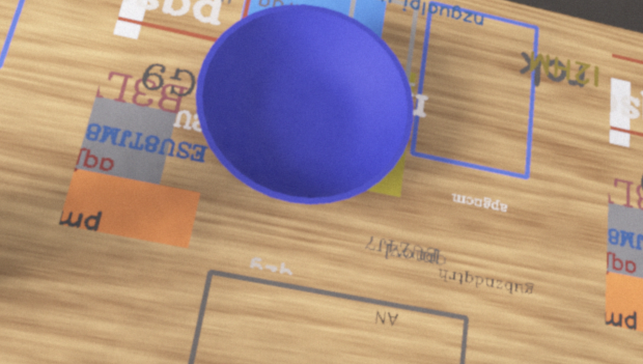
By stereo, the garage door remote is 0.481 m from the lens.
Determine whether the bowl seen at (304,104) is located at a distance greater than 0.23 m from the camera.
Yes.
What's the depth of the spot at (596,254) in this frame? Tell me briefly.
0.364 m or so.
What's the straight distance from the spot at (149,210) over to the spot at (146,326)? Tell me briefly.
~0.053 m
